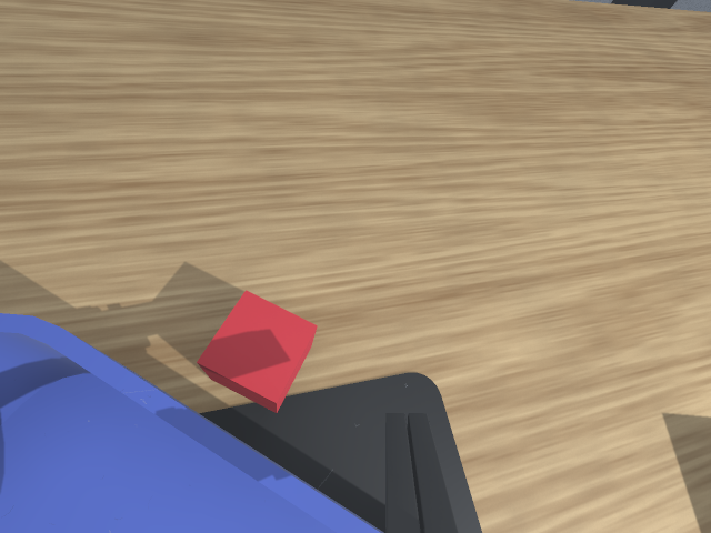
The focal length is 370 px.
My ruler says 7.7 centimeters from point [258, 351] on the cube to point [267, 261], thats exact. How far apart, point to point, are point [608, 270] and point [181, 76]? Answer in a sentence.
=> I get 35.9 centimeters.
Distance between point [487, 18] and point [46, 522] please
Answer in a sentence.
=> I get 54.4 centimeters.
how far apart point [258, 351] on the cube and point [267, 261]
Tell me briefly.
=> Using the given value, 7.7 centimeters.
